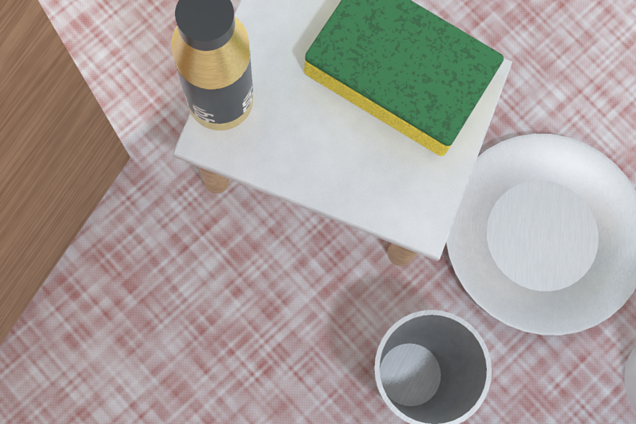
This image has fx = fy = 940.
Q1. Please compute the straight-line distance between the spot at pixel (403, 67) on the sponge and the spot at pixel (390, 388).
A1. 231 millimetres

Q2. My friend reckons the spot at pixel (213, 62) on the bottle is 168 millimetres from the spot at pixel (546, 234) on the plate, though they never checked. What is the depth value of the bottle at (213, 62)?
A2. 498 millimetres

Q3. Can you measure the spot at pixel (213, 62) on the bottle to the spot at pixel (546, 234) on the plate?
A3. 314 millimetres

